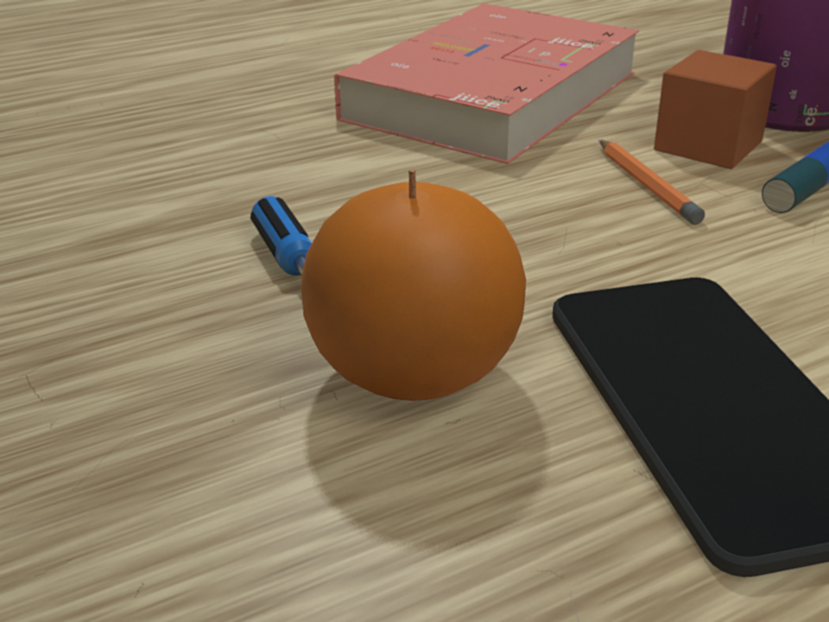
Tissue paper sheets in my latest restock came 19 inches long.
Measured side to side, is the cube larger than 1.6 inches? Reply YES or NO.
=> YES
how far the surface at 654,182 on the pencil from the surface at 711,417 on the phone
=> about 7.6 inches
